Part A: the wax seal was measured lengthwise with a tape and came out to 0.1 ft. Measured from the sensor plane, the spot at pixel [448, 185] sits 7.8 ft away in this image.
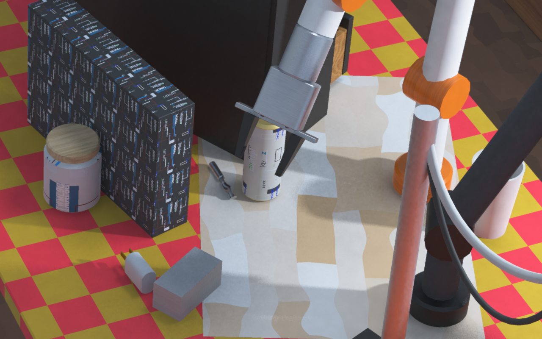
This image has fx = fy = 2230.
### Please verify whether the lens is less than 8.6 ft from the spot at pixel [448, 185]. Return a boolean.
true

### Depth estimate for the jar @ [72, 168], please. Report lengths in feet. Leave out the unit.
7.5

